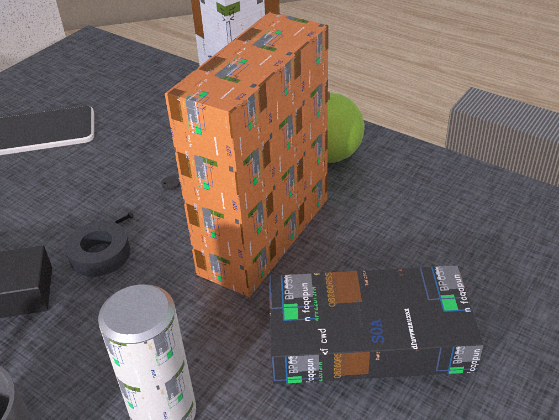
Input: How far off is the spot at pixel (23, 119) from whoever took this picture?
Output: About 89.2cm.
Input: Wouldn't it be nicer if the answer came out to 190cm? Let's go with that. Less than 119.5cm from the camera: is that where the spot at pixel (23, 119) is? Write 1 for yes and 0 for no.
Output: 1
